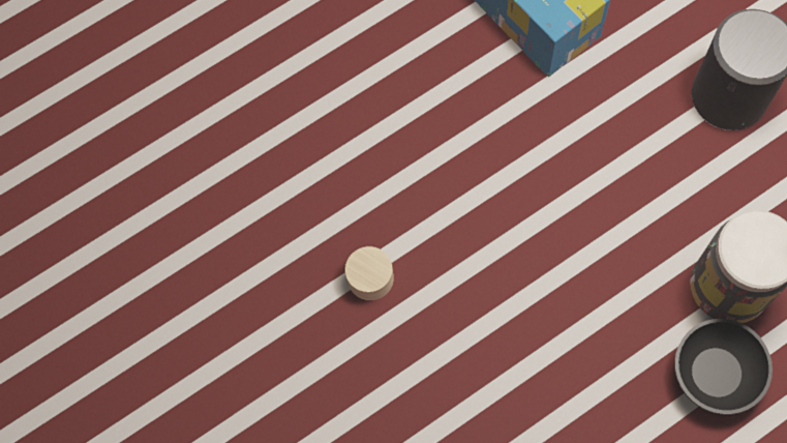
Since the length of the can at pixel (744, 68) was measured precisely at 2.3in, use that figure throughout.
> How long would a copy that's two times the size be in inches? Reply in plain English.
That would be 4.6in.
